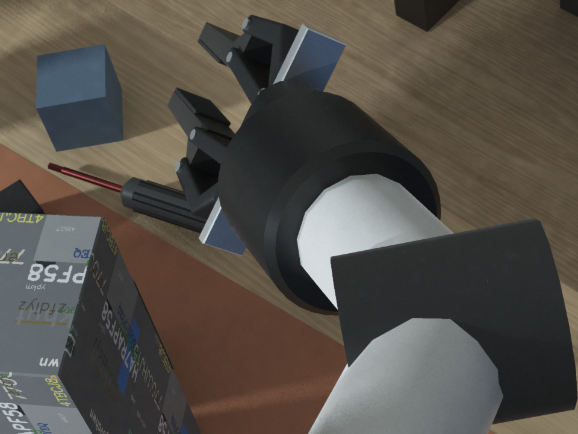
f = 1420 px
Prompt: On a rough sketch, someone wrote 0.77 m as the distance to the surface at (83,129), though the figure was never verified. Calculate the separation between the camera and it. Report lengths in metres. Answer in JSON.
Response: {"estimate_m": 0.847}

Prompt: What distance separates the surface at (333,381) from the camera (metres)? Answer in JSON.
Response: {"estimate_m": 0.742}

